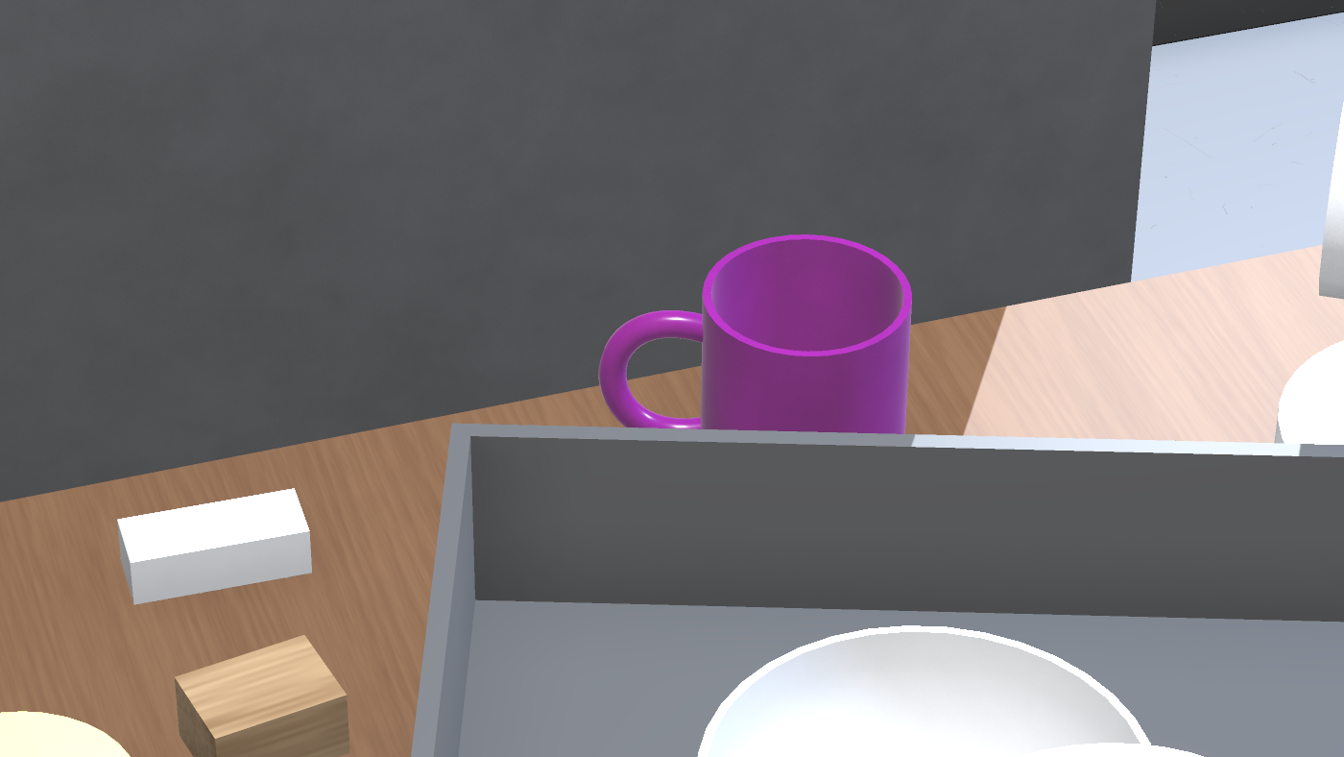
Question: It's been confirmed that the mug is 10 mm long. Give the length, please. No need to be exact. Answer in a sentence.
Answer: Roughly 10 cm. The 10 mm figure must have the wrong number or unit.

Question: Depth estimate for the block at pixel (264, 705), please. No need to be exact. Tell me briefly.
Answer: Looks like 135 cm.

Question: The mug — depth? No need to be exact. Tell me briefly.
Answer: Approximately 149 cm.

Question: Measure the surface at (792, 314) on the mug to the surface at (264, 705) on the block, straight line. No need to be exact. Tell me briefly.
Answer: Approximately 26 cm.

